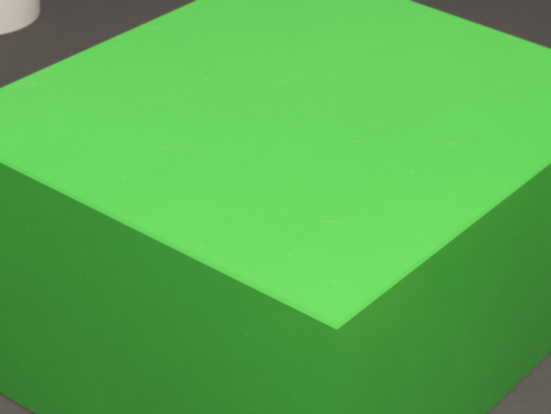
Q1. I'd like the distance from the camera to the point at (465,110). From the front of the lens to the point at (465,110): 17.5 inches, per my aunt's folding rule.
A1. That's 17.5 inches.

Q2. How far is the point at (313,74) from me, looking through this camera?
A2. 18.1 inches from the camera.

